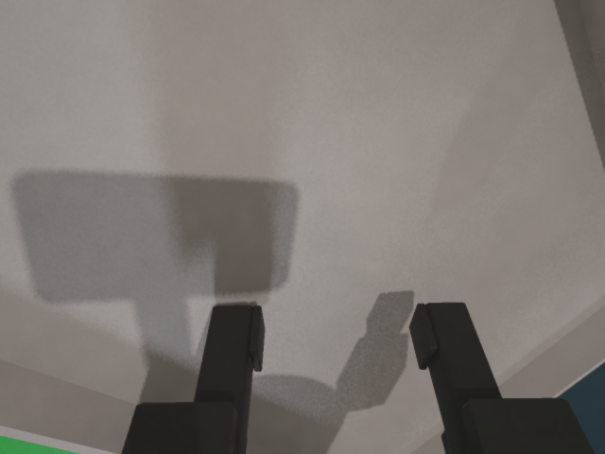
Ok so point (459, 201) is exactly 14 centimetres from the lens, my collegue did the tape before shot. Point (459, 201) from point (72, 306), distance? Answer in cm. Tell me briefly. It comes to 14.2 centimetres.
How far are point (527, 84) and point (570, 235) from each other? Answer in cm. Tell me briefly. Straight line: 8.7 centimetres.
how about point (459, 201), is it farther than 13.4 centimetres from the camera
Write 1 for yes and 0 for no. 1
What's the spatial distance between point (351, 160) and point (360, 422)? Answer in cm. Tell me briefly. I get 15.3 centimetres.
